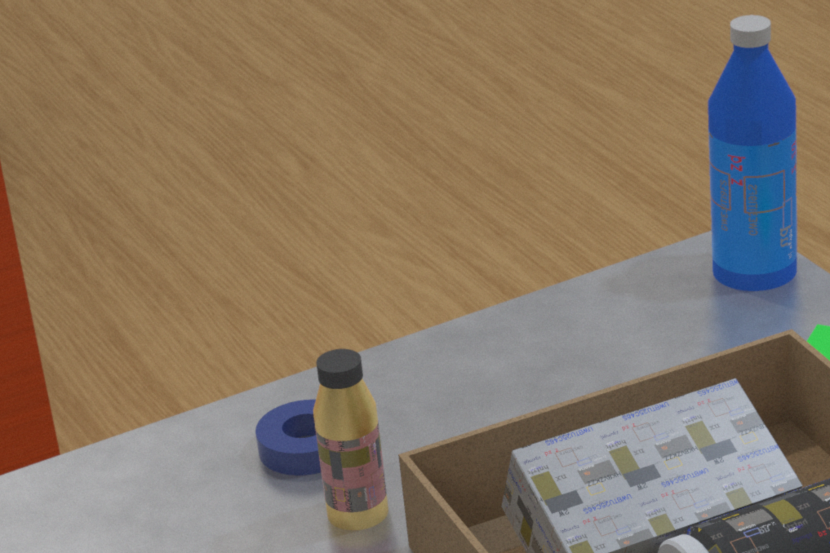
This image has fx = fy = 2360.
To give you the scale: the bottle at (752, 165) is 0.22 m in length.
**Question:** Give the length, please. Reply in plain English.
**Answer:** The answer is 0.22 m.

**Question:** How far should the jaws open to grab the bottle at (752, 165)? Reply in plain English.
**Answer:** 0.07 m

